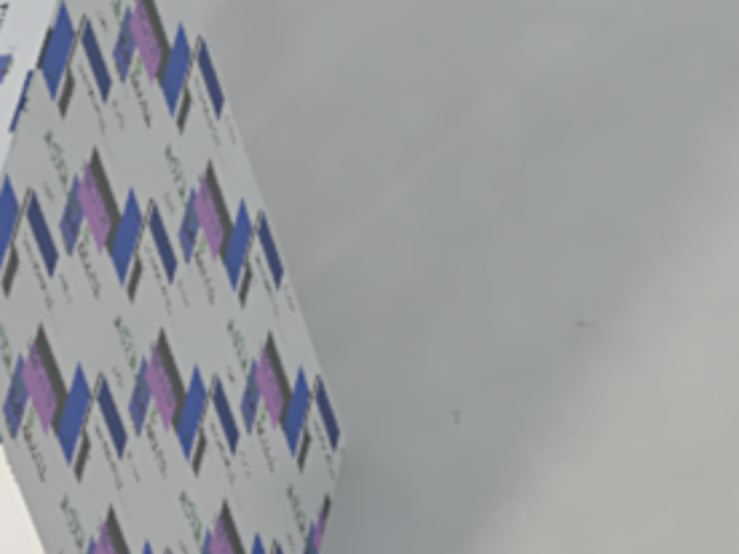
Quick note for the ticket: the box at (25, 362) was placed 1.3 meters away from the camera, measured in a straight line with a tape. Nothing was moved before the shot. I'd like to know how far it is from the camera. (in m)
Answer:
1.3 meters
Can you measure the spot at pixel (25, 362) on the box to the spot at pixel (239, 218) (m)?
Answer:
0.16 meters
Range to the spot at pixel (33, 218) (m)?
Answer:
1.31 meters
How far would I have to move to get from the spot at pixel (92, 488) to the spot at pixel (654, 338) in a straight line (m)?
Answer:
0.24 meters
